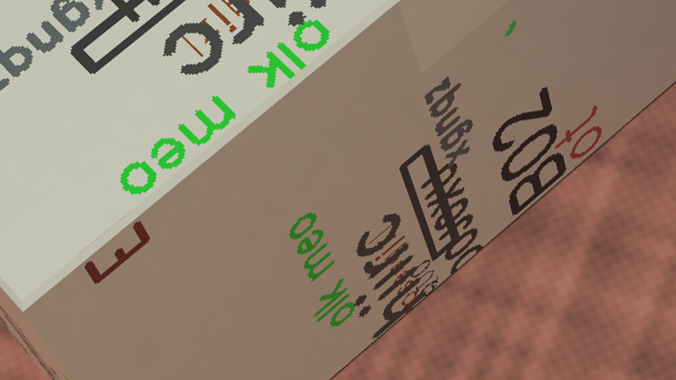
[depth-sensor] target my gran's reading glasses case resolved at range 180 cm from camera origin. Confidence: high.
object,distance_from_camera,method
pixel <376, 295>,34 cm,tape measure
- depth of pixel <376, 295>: 34 cm
